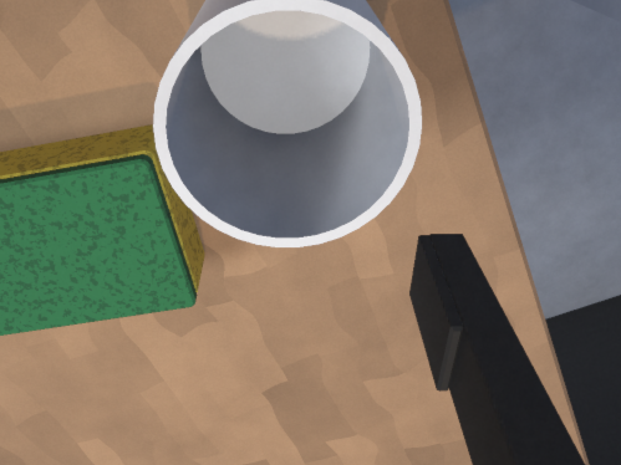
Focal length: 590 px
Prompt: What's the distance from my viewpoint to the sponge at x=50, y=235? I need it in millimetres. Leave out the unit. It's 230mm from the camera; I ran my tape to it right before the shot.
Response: 230

